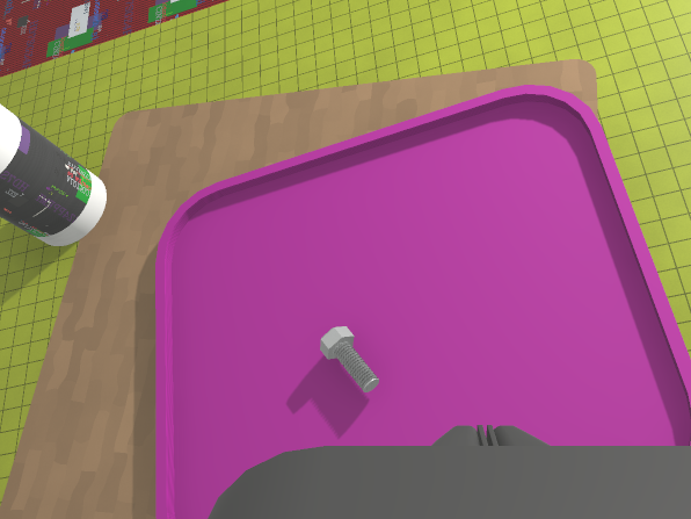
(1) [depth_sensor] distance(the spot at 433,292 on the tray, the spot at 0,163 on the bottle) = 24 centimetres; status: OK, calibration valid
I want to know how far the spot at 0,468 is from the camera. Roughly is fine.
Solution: The depth is 39 centimetres.
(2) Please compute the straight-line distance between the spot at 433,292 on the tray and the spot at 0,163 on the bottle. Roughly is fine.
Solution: Straight line: 24 centimetres.
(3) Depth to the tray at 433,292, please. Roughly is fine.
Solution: The depth is 34 centimetres.
